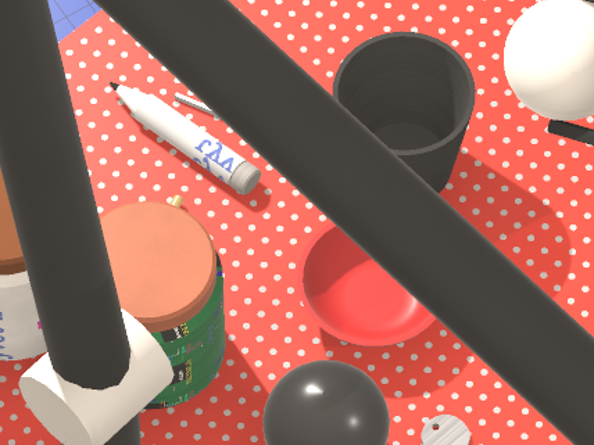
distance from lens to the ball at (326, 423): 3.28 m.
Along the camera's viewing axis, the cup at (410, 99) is 3.42 m out.
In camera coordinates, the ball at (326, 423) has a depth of 3.28 m.
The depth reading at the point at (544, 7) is 3.32 m.
